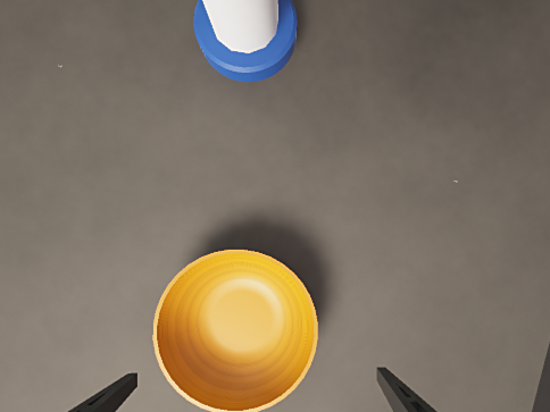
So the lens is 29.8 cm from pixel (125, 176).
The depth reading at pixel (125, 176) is 29.8 cm.
